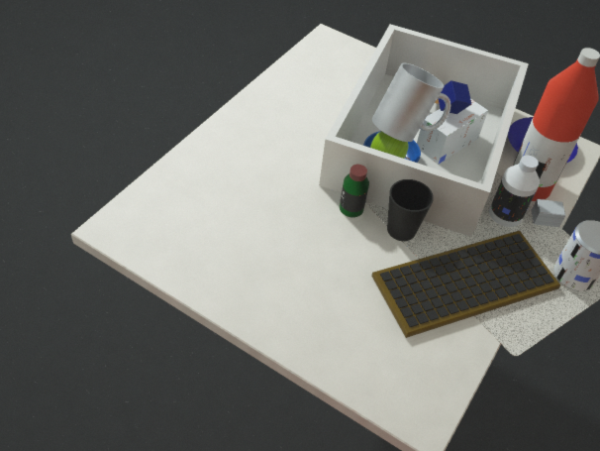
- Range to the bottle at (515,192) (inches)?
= 48
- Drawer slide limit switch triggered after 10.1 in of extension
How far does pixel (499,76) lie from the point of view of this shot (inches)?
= 57
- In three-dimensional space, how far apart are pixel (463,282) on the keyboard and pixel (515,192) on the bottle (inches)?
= 7.6
